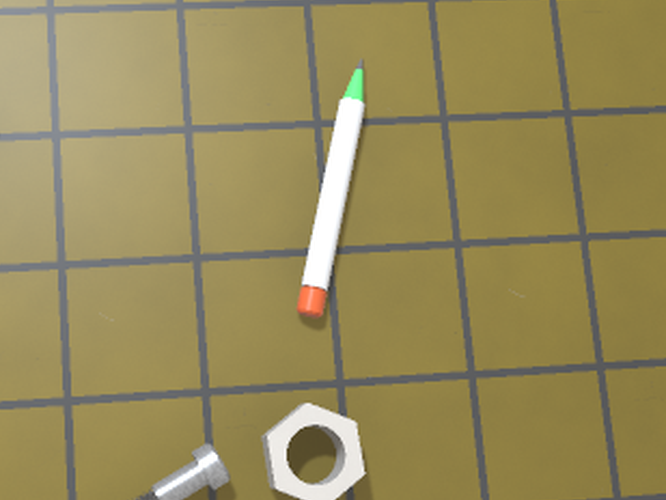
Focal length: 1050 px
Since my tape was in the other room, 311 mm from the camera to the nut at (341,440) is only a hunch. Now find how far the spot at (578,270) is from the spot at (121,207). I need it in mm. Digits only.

177

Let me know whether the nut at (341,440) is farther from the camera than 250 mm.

yes

